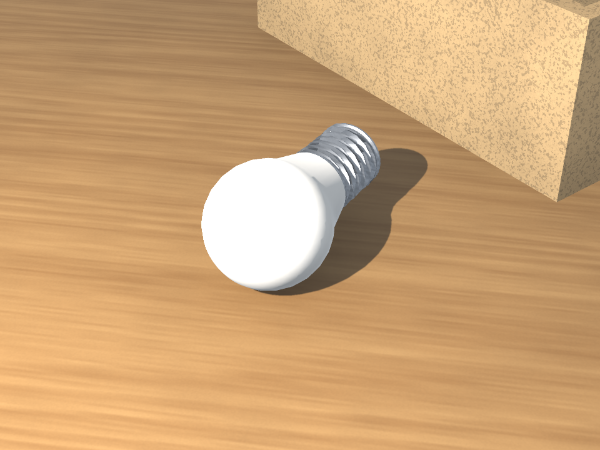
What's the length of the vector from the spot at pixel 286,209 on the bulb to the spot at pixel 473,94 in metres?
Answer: 0.123
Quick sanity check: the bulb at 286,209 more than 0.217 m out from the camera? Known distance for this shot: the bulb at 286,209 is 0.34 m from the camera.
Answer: Yes.
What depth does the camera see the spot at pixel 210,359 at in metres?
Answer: 0.34
